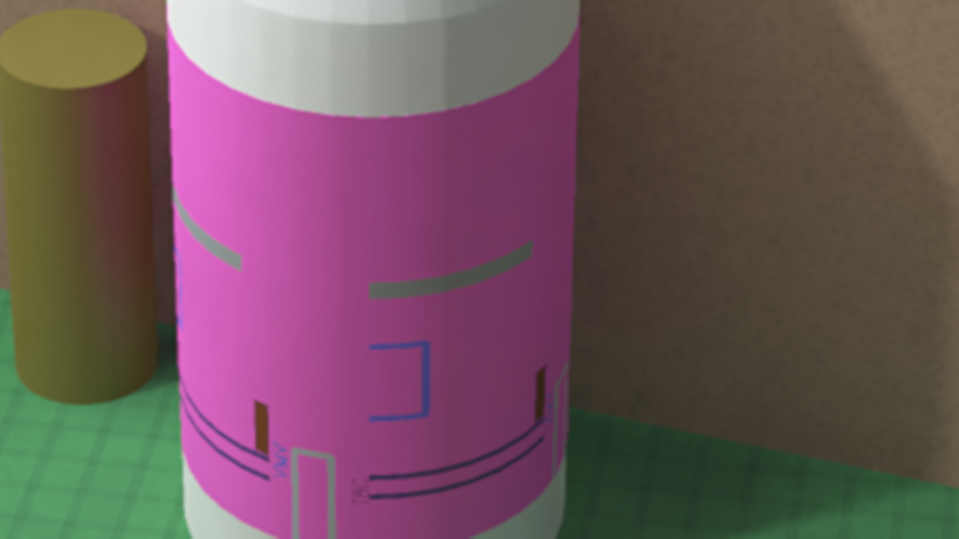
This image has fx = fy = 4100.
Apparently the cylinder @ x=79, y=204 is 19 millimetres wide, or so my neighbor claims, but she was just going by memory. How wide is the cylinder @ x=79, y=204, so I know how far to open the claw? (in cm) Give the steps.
Distance from the camera: about 75.4 cm
Edges: (6, 209), (152, 204)
Span in pixels = sqrt((152 - 6)^2 + (209 - 204)^2) = 146 px
Physical span = distance from the camera * span in pixels / focal length = 75.4 * 146 / 4100 = 2.7 cm
